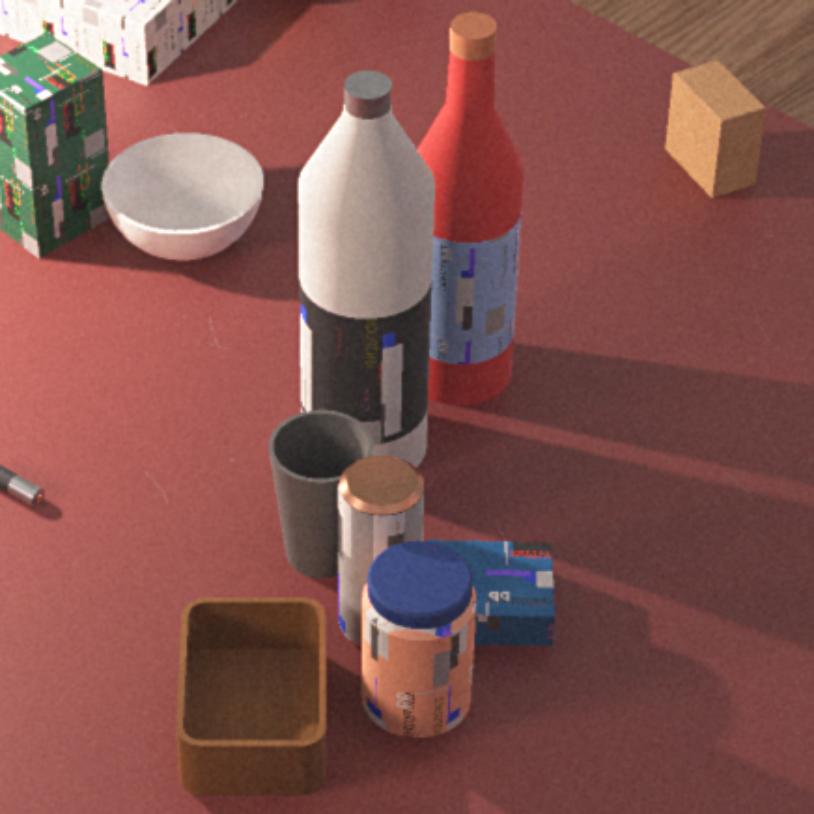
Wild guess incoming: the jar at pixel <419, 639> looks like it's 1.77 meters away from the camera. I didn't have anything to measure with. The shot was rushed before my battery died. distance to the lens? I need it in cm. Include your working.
Physical size ≈ 12.6 cm
Opposite edges: (419, 542), (419, 736)
Apparent size = 736 − 542 = 194 px
Focal length ≈ 2700 px
Distance = focal length × physical size ÷ apparent size = 2700 × 12.6 ÷ 194 = 175.4 cm
